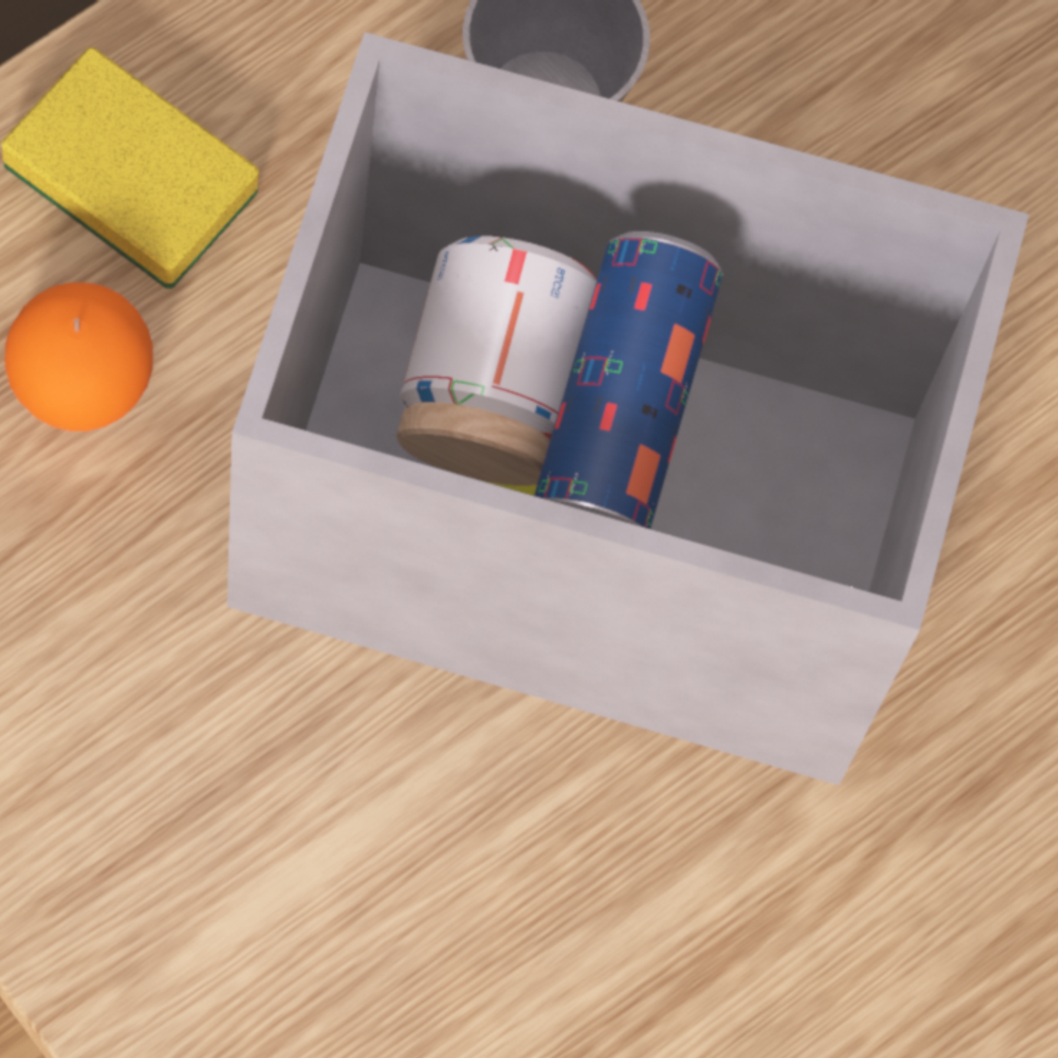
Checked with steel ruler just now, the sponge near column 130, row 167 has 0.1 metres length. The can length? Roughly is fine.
About 0.1 metres
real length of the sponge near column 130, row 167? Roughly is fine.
0.1 metres
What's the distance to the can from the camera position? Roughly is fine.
About 1.5 metres
